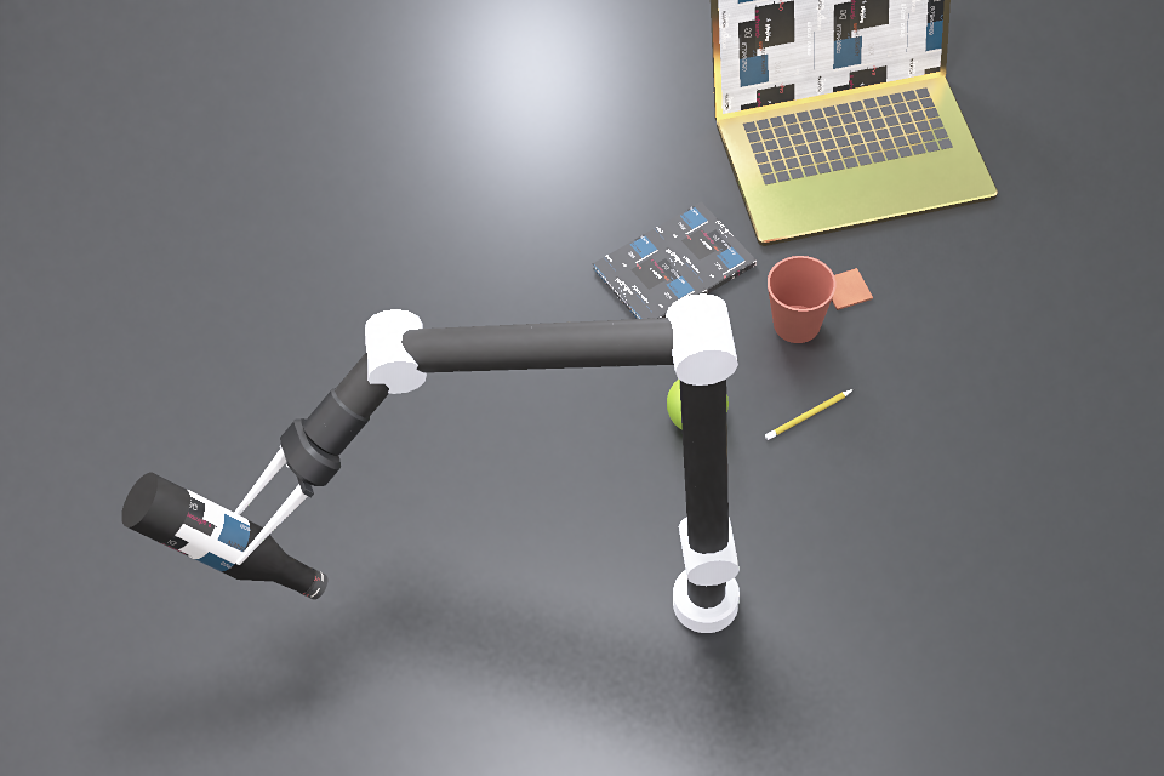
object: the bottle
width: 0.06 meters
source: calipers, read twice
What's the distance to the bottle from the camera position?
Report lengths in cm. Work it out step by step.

Actual size = 6.0 cm (given)
Edges: (213, 567), (239, 515)
Size in pixels = √((239 - 213)² + (567 - 515)²) = 58 px
Focal length ≈ 1890 px
Depth = focal length · actual size / size in pixels = 1890 · 6.0 / 58 = 195.5 cm
